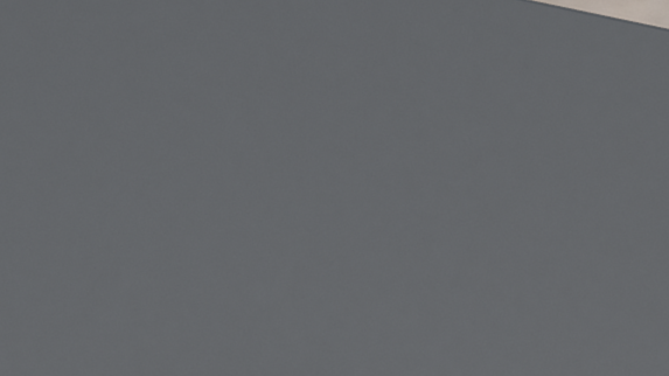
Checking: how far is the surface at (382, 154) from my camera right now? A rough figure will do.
The depth is 1.2 m.
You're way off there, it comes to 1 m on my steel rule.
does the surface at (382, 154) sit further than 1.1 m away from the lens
no
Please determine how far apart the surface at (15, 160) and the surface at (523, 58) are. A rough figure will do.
0.2 m
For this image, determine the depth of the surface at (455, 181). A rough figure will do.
That's 1 m.
